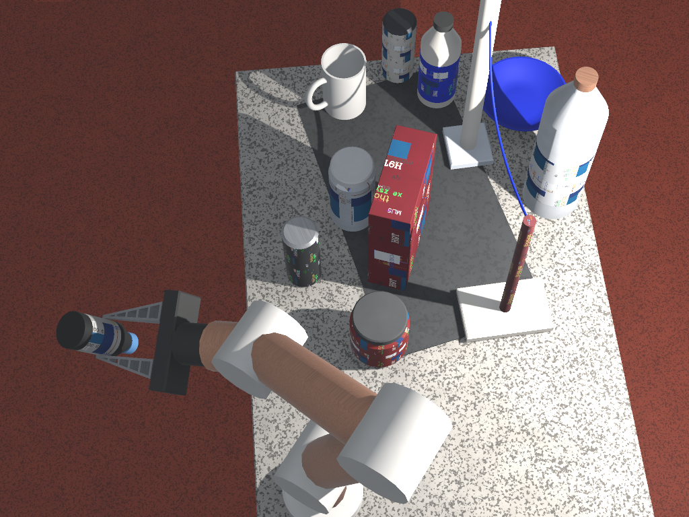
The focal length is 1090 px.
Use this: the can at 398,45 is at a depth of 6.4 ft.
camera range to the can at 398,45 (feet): 6.4
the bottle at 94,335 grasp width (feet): 0.2
